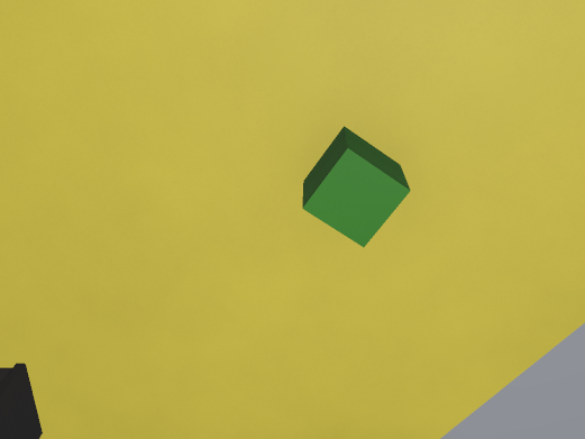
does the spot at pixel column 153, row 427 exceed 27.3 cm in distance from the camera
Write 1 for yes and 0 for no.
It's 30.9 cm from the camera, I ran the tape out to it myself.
1
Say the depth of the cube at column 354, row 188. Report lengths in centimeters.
21.9 cm
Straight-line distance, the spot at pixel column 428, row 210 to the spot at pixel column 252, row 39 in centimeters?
10.1 cm
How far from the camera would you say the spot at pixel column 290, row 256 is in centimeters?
26.5 cm
